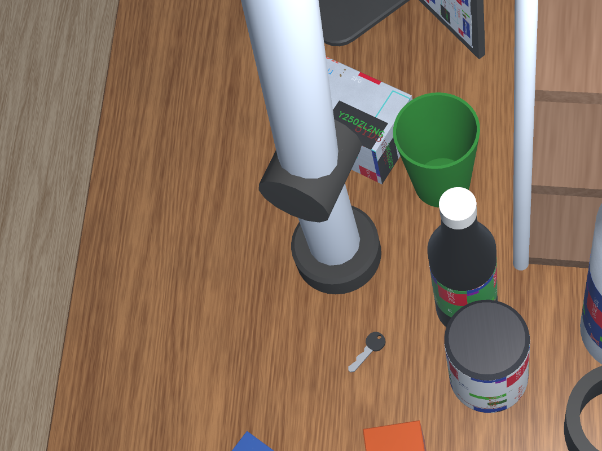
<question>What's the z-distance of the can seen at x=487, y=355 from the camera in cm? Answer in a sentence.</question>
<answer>The camera is 106.2 cm from the can seen at x=487, y=355.</answer>
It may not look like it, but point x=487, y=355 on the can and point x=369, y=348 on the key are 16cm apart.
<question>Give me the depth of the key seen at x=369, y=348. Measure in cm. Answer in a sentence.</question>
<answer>The camera is 117.3 cm from the key seen at x=369, y=348.</answer>
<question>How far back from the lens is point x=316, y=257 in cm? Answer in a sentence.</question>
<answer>That's 117.9 cm.</answer>
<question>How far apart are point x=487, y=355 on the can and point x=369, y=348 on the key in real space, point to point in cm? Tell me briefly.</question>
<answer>16 cm</answer>
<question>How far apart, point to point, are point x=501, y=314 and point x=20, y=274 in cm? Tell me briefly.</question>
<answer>130.1 cm</answer>
